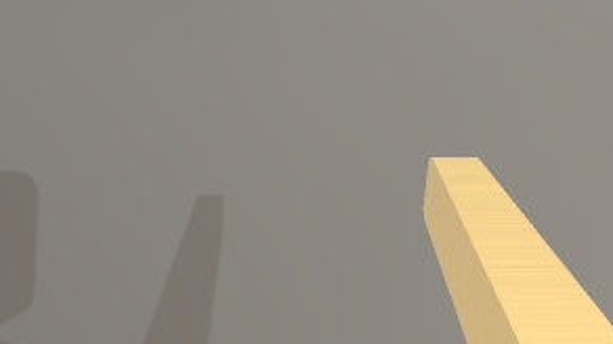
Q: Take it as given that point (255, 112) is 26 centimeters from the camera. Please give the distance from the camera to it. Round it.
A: 26 centimeters.
